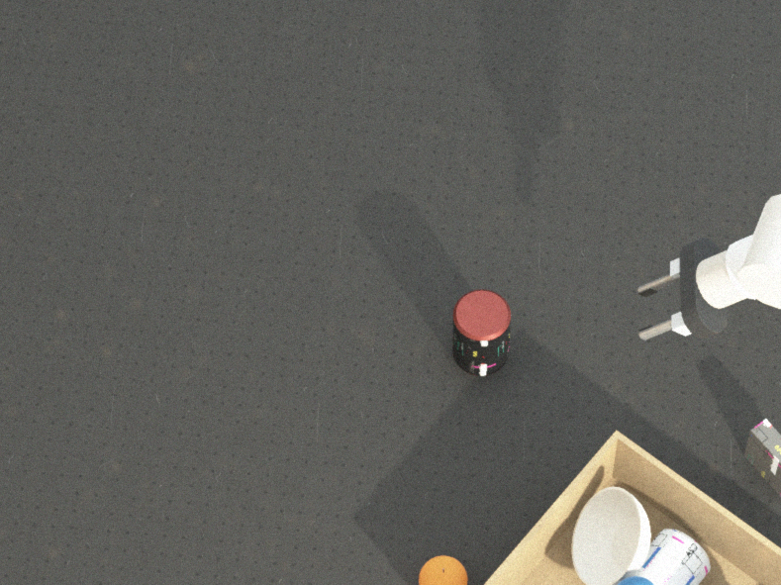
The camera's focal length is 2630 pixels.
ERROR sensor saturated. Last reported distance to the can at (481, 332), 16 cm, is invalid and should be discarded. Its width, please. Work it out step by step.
Distance ~ 335.4 cm
Edge pixels: (452, 332), (509, 332)
Apparent size = 509 - 452 = 57 px
Actual size = distance * apparent size / focal length = 335.4 * 57 / 2630 = 7.3 cm
